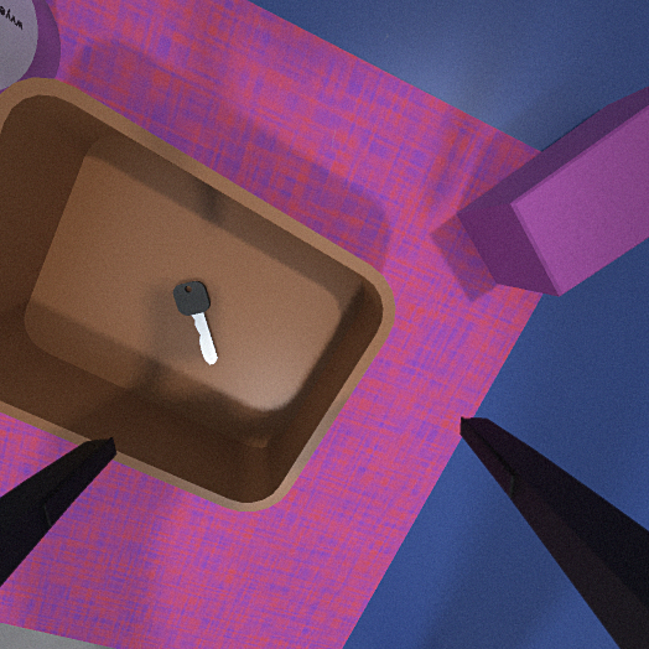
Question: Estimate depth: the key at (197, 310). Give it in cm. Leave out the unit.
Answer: 19.5

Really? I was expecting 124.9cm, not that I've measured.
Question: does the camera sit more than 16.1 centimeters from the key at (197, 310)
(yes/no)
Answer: Yes.

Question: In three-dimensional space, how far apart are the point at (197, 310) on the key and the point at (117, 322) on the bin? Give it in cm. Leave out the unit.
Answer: 5

